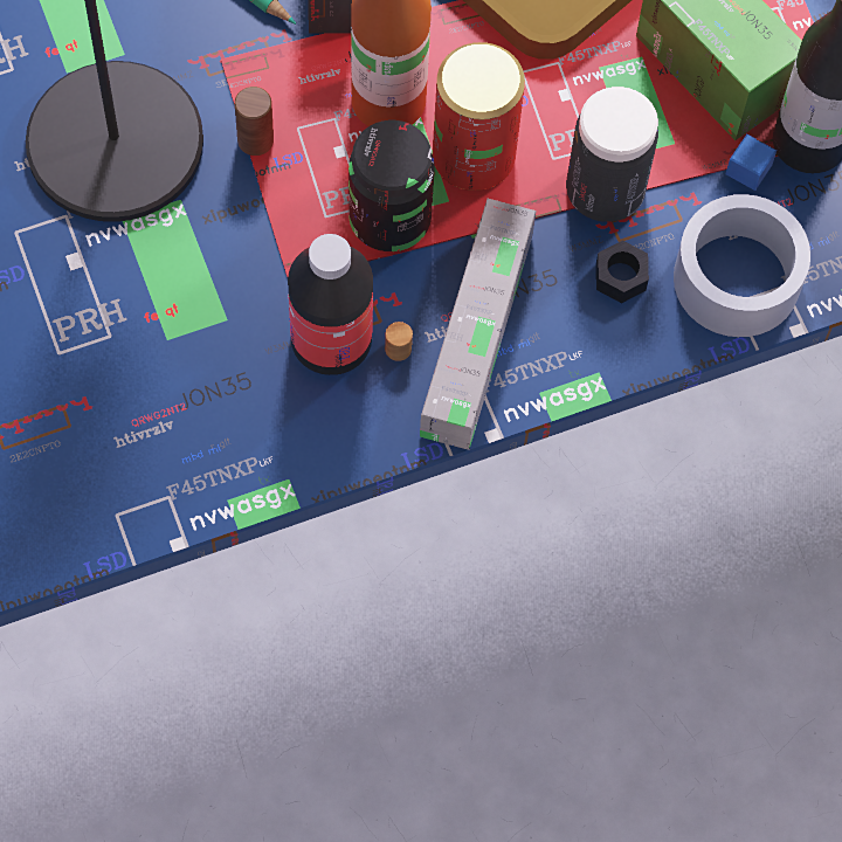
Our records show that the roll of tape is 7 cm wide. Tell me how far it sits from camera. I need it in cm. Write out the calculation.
Real span = 7.0 cm (given)
Edge pixels: (680, 248), (802, 283)
Apparent span = √((802 - 680)² + (283 - 248)²) = 127 px
Focal length ≈ 2530 px
Distance from the camera = focal length · real span / apparent span = 2530 · 7.0 / 127 = 139.4 cm
